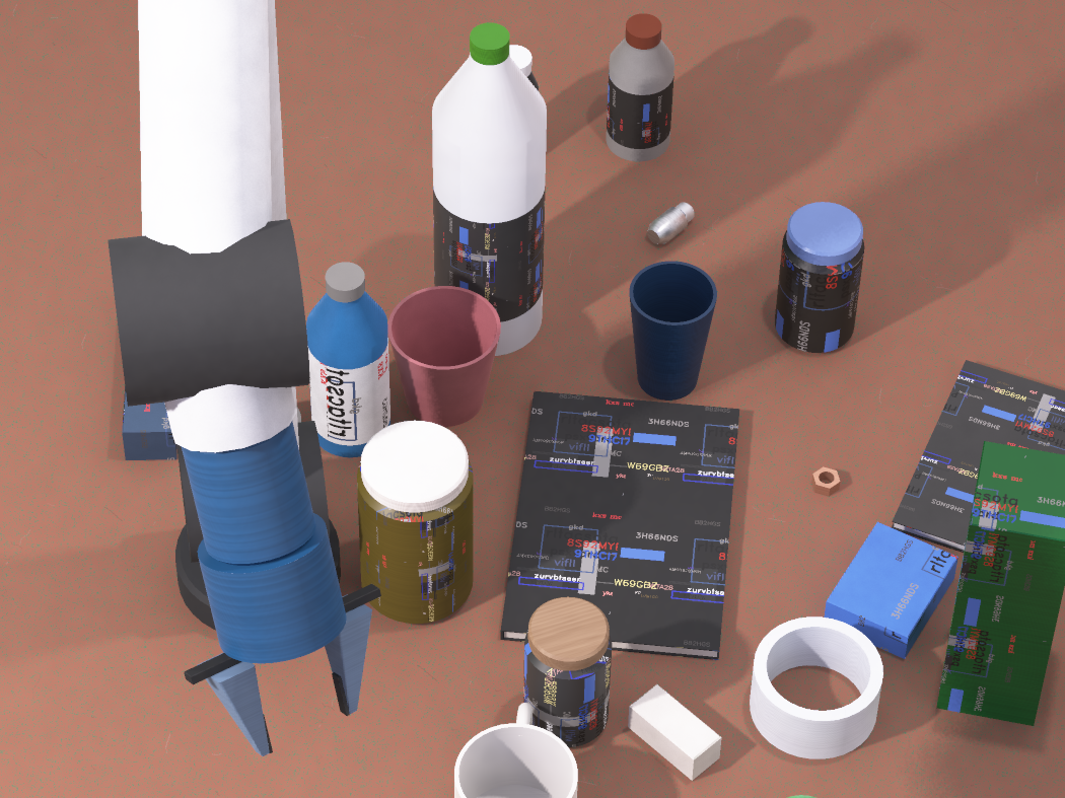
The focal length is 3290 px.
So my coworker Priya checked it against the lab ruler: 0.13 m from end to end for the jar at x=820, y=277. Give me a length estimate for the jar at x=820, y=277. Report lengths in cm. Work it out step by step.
Physical span = 13.0 cm (given)
So the length is 13.0 cm.
